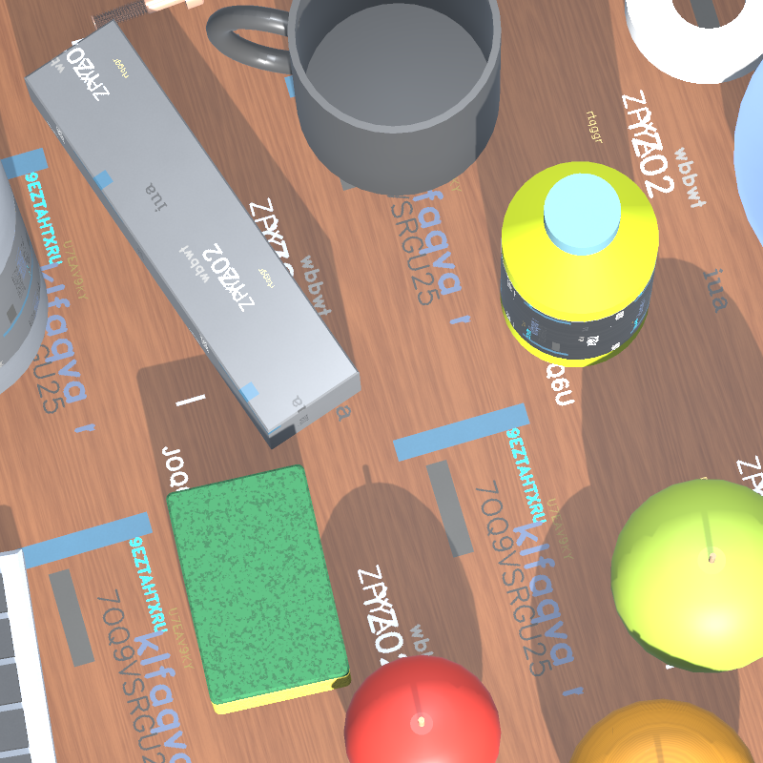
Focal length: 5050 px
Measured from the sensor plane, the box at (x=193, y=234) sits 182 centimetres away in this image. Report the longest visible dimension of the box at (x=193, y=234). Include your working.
Depth: about 182.0 cm (from the question)
Edge pixels: (66, 49), (319, 417)
Span in the image = sqrt((319 - 66)^2 + (417 - 49)^2) = 447 px
Actual span = depth * span in the image / focal length = 182.0 * 447 / 5050 = 16.1 cm
